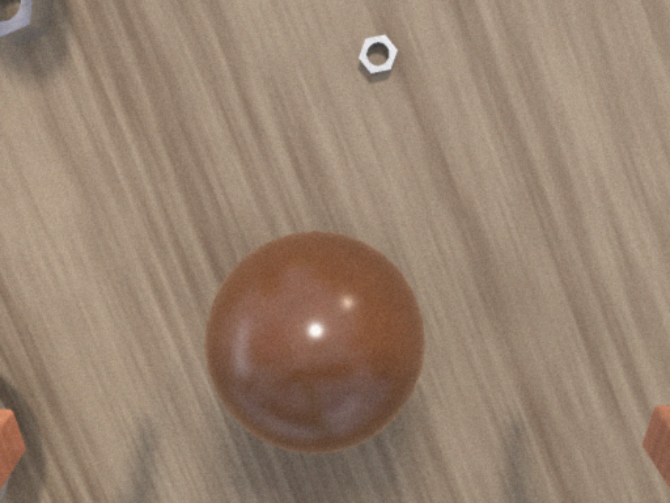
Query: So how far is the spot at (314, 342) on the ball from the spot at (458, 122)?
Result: About 3.3 inches.
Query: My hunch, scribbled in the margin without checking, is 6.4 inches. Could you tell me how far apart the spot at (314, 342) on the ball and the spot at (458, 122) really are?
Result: About 3.3 inches.
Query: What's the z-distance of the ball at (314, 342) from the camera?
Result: About 4.8 inches.
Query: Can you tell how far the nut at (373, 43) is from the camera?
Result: About 6.4 inches.
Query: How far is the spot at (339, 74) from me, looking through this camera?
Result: About 6.7 inches.
